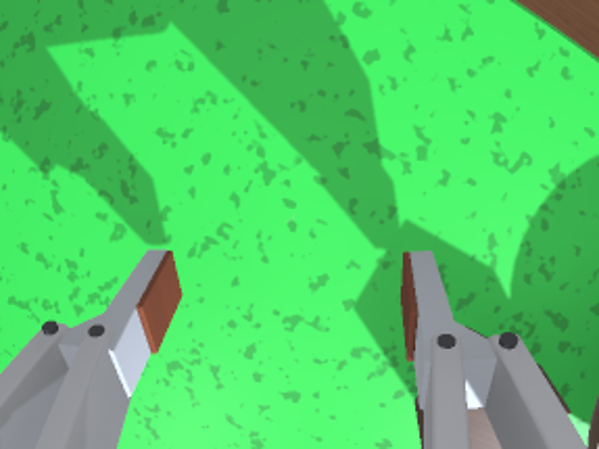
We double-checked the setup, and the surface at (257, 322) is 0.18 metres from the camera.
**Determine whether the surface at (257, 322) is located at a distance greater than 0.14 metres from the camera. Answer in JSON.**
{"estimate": true}

